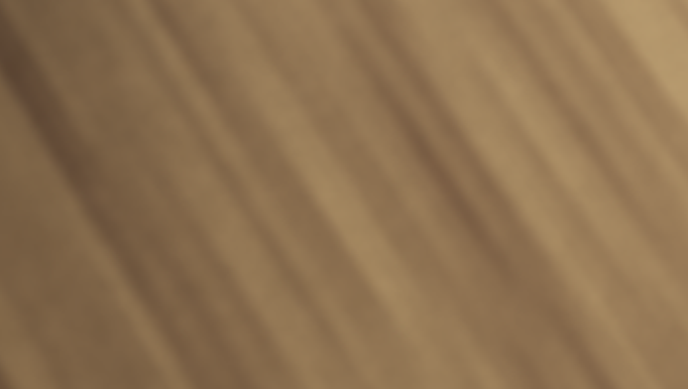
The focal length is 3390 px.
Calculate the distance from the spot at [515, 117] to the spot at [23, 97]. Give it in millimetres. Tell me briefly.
approx 53 mm

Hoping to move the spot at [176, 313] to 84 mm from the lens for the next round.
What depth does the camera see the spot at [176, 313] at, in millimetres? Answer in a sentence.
It's 351 mm away.

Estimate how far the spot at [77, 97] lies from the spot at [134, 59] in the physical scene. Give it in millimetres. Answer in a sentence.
I'd say 8 mm.

